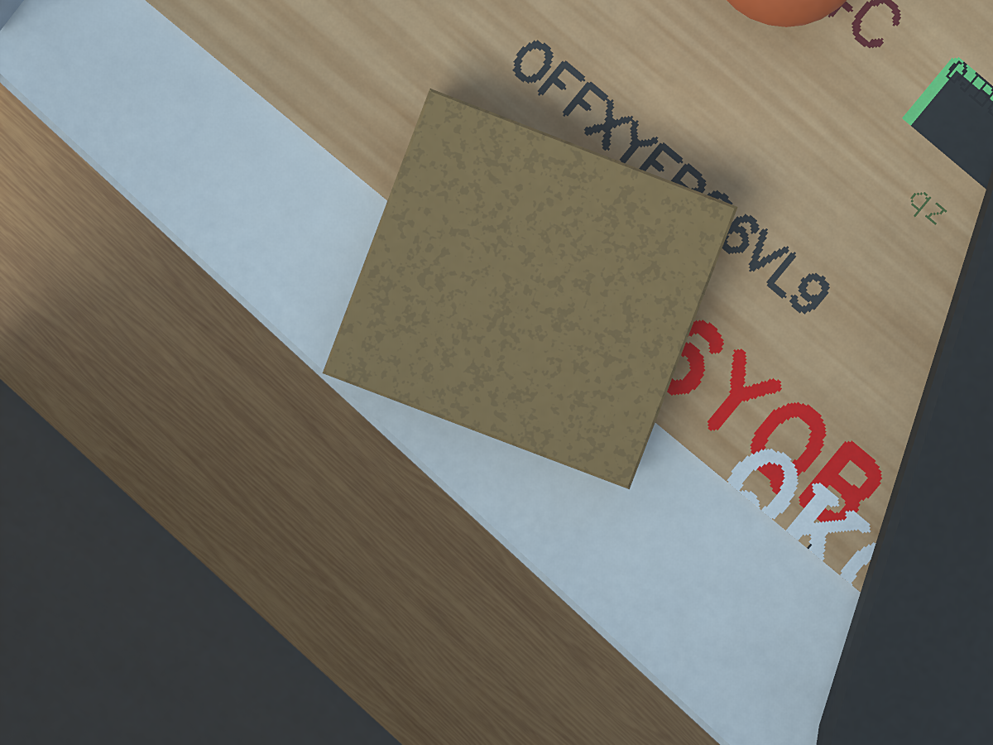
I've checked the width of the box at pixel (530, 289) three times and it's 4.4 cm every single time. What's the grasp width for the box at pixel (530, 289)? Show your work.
Real size ≈ 4.4 cm (from the question)
Answer: 4.4 cm
